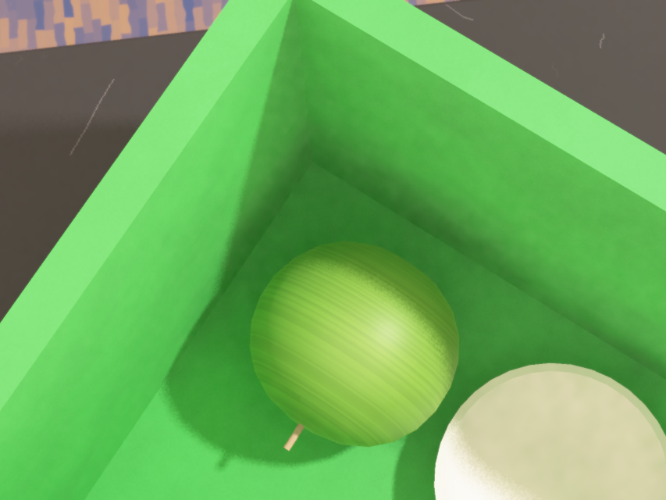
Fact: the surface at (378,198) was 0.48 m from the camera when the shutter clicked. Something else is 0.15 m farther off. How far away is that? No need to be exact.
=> 0.63 m.
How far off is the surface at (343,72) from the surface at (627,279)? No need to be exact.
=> About 0.1 m.
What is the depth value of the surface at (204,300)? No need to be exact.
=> About 0.46 m.
